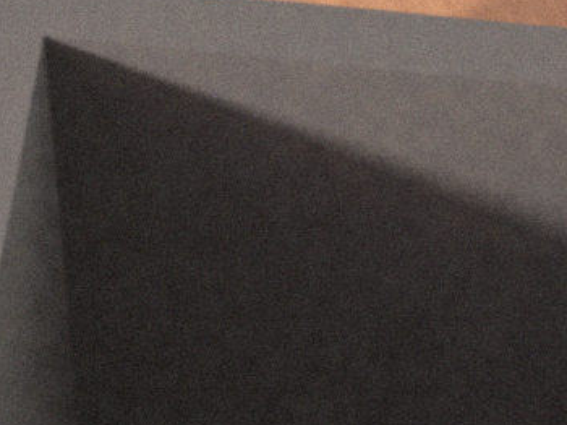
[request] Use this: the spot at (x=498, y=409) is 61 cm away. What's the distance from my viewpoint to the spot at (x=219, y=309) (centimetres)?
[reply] 59
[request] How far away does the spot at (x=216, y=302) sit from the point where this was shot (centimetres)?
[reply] 59
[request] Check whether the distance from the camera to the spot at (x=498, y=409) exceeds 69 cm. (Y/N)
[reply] N.
